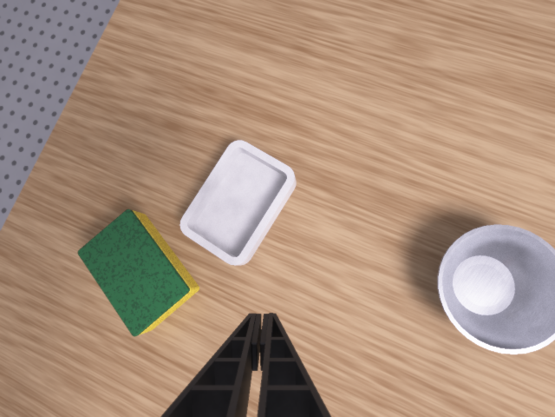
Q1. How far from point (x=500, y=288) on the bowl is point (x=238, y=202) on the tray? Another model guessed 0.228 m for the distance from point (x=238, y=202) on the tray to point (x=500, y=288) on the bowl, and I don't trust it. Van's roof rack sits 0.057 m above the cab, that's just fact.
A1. approx 0.242 m

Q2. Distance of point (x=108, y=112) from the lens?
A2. It's 0.37 m away.

